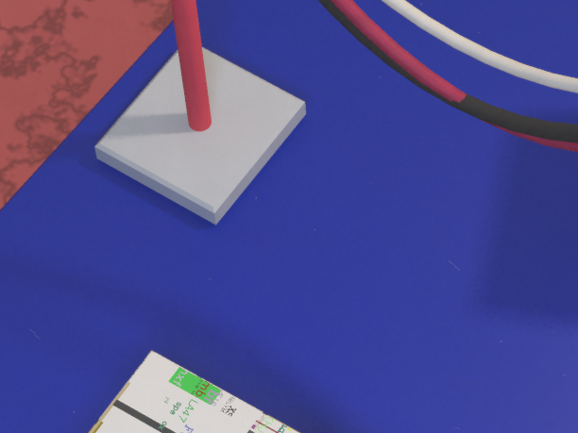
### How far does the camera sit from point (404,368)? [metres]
Close to 1.25m.

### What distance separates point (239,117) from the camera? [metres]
I'd estimate 1.32m.

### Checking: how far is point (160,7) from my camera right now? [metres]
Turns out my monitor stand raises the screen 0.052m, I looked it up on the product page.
About 2.13m from the camera.

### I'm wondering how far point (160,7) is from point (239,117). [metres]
They're about 0.83m apart.

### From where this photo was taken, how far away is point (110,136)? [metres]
Looks like 1.31m.

